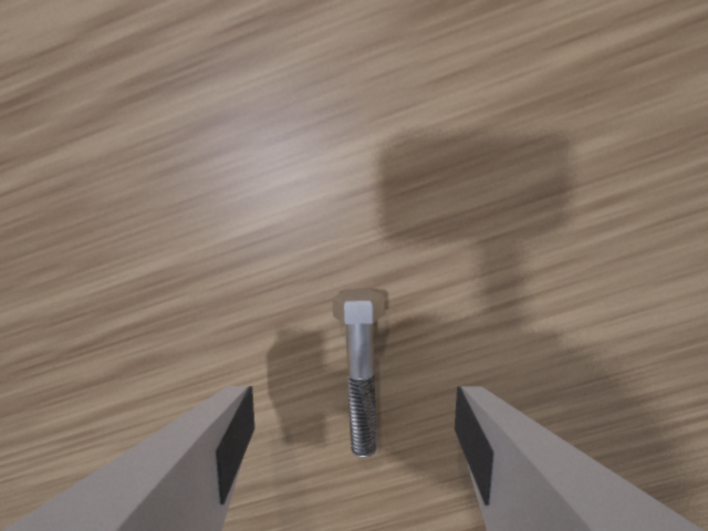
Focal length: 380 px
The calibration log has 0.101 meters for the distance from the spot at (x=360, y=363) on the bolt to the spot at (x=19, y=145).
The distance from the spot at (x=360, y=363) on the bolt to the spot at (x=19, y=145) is 0.101 meters.
